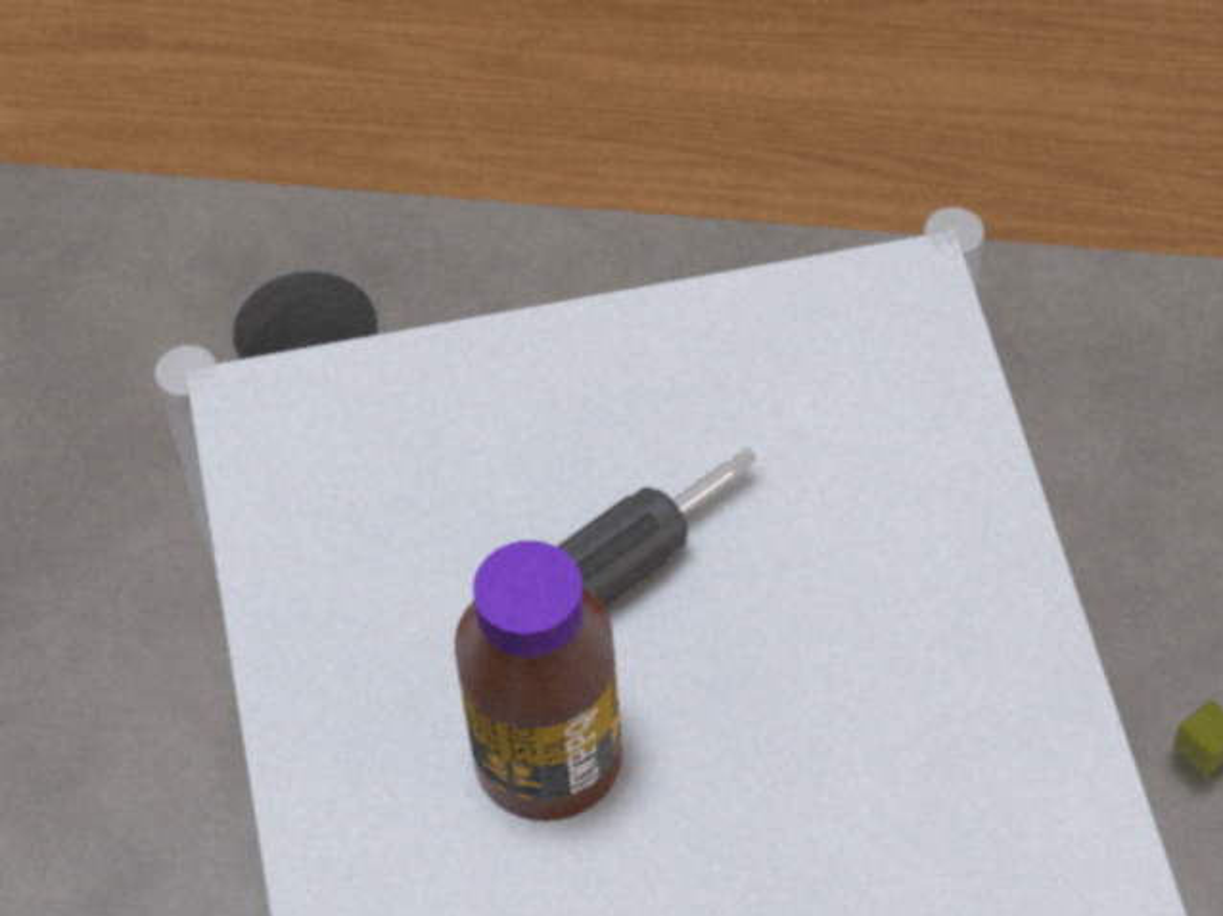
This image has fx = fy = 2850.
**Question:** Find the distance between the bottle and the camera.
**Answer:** approx. 79.4 cm

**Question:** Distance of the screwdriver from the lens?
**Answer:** approx. 88.4 cm

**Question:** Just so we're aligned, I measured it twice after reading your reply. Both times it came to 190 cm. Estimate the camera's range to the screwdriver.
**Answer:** 190 cm

